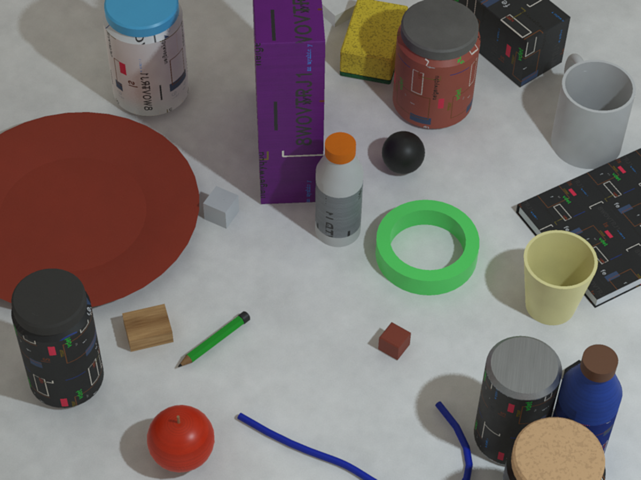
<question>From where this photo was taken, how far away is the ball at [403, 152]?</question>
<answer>Approximately 5.1 ft</answer>
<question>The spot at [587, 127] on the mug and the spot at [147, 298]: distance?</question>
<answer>Approximately 1.6 ft</answer>
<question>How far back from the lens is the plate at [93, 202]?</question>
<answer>Approximately 5.1 ft</answer>
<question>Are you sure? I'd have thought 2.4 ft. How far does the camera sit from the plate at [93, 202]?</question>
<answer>Approximately 5.1 ft</answer>
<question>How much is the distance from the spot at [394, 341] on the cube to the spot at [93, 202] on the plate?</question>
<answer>Approximately 1.2 ft</answer>
